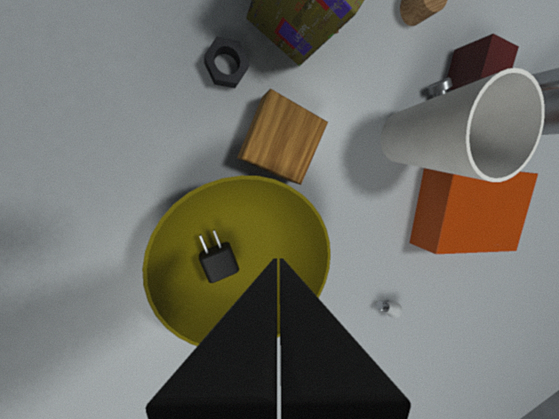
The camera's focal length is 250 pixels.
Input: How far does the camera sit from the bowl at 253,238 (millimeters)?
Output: The camera is 255 mm from the bowl at 253,238.
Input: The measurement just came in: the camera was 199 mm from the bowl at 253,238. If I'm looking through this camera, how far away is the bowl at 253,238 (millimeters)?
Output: The depth is 199 mm.
